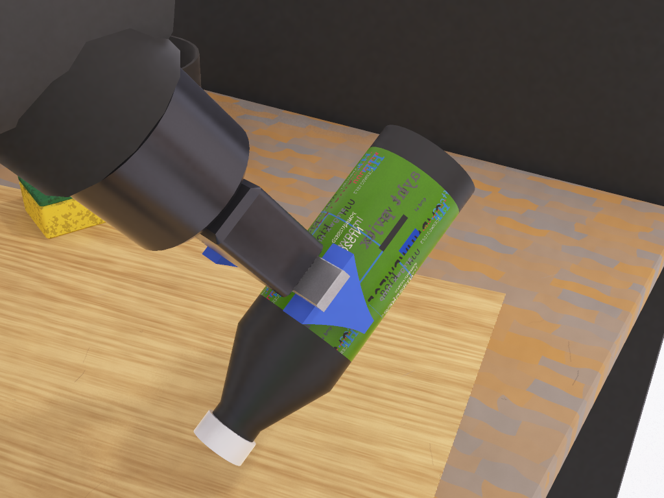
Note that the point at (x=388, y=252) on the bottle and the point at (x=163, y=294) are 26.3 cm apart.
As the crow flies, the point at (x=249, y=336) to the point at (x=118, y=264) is 28 cm.
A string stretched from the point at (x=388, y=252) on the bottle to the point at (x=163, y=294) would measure 26.3 cm.
